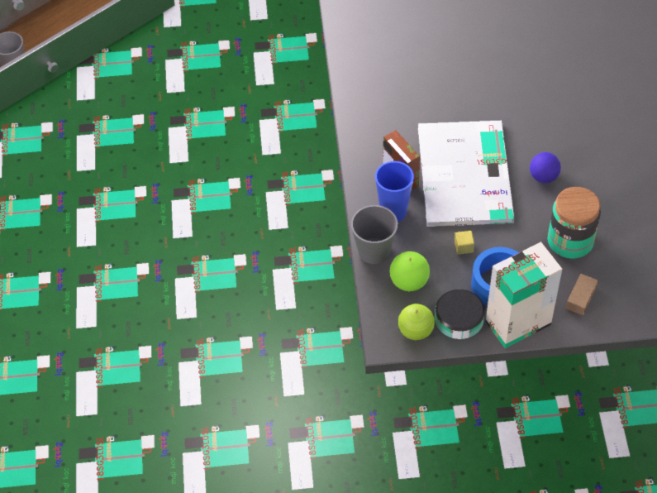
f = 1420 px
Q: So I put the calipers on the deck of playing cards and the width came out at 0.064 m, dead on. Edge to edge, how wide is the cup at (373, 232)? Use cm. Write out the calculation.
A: Distance ≈ 251.6 cm
Edges: (354, 234), (394, 234)
Apparent size = 394 - 354 = 40 px
Physical size = distance * apparent size / focal length = 251.6 * 40 / 1420 = 7.1 cm
